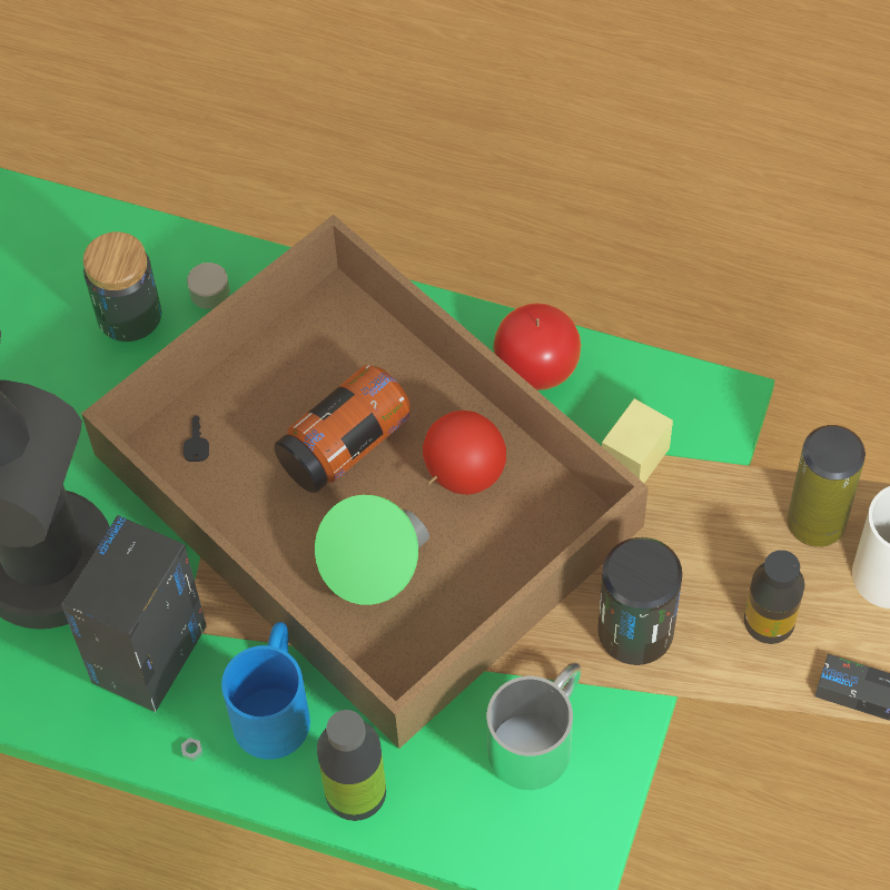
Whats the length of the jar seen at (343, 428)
Around 0.13 m, longest side.
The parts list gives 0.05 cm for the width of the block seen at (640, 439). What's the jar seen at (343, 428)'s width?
0.06 m or so.
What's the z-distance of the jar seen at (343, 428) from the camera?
Estimated at 2.07 m.
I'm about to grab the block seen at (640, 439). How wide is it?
That 0.05 cm doesn't fit this picture. I'd estimate 0.05 m.
